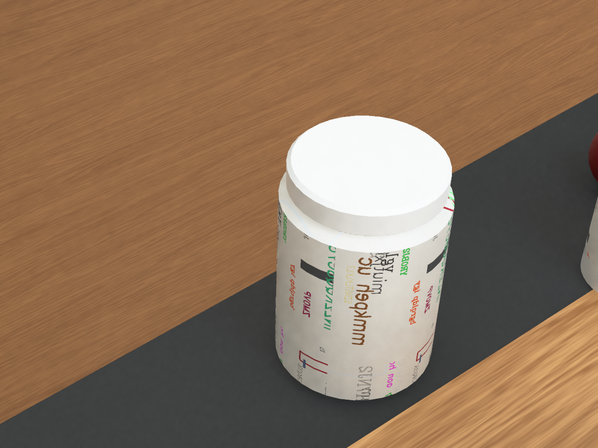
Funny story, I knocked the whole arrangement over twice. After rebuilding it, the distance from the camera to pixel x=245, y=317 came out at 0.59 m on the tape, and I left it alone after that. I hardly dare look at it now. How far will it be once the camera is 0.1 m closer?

0.49 m

